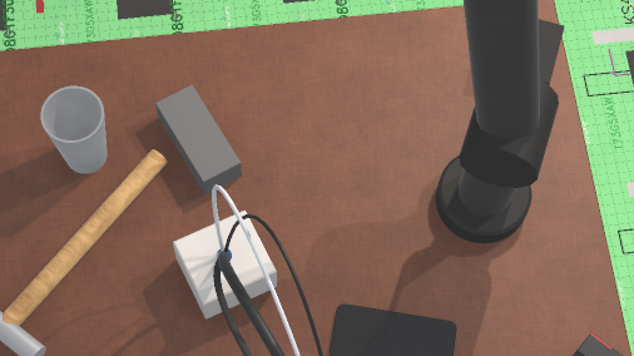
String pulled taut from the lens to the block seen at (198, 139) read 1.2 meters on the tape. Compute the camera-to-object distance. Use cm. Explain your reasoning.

Distance from the camera = 120.0 cm, as given
Answer: 120.0 cm
